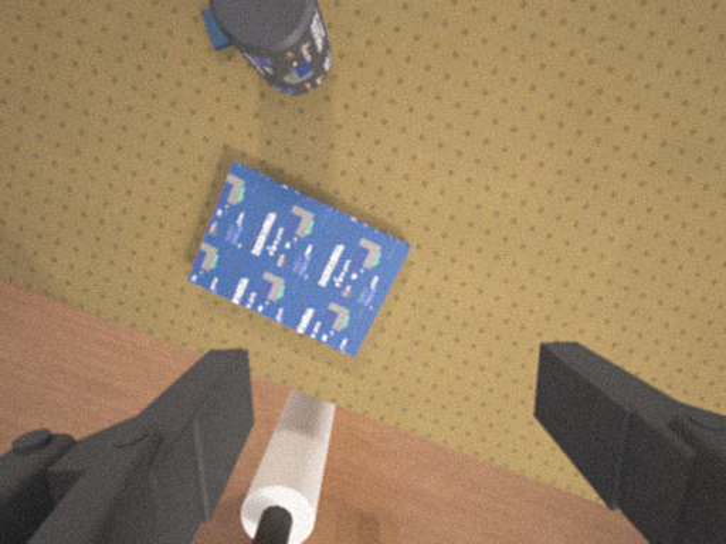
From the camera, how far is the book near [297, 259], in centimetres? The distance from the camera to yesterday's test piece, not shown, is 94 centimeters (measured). It's roughly 36.5 centimeters from the lens.
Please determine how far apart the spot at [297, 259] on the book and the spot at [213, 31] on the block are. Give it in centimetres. About 23 centimeters.
